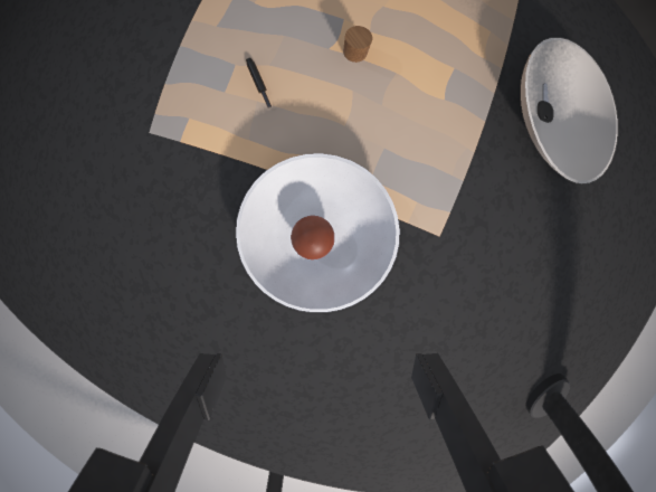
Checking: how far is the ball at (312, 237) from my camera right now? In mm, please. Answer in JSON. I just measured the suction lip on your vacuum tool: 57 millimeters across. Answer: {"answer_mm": 240}
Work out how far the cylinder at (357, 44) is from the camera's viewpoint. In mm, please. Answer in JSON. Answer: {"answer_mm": 200}
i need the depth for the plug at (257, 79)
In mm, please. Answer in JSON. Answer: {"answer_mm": 233}
